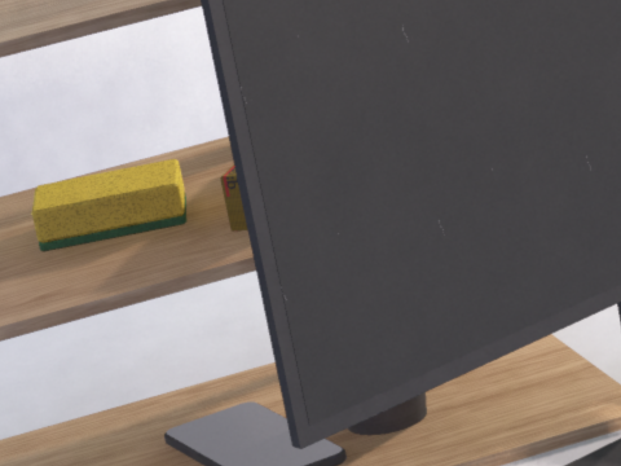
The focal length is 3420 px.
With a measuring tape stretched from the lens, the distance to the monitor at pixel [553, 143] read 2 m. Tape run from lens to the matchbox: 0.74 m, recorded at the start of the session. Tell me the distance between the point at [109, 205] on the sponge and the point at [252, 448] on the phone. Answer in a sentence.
I get 0.19 m.

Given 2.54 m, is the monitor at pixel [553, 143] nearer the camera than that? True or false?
true

